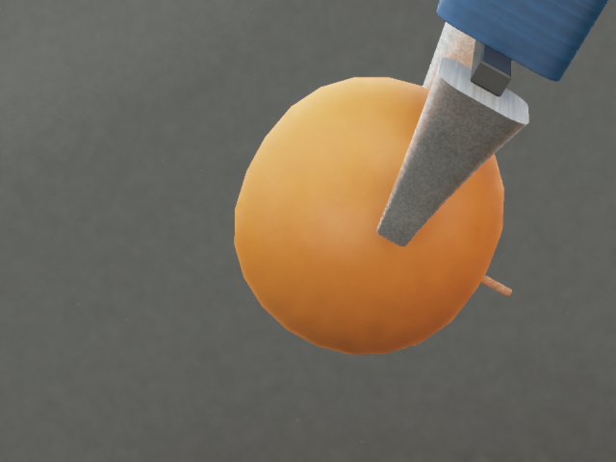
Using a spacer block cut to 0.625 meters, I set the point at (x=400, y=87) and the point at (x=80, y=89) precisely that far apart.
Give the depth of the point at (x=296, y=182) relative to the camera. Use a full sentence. In camera coordinates, the point at (x=296, y=182) has a depth of 0.42 meters.
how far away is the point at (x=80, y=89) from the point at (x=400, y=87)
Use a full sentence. Measured point to point, the point at (x=400, y=87) and the point at (x=80, y=89) are 0.625 meters apart.
